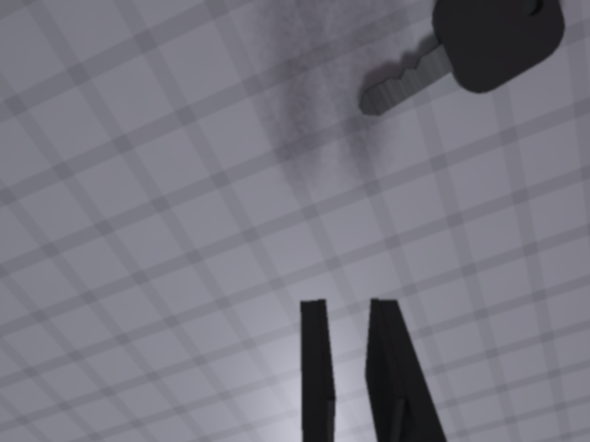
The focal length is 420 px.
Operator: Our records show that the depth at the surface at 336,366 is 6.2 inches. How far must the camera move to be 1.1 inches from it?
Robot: 5.1 inches
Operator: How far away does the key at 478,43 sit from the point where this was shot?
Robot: roughly 4.1 inches
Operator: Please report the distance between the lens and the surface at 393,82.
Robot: roughly 4.3 inches
